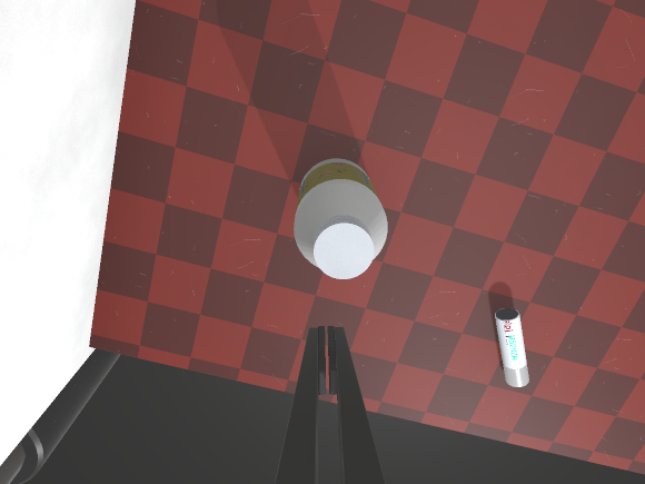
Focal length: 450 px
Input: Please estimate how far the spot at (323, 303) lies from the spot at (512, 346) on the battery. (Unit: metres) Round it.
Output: approximately 0.15 metres
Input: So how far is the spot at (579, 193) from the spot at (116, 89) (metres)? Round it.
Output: approximately 0.33 metres
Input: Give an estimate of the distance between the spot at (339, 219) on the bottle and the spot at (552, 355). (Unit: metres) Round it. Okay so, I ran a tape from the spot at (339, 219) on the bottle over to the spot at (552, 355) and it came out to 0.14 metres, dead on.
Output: 0.14 metres
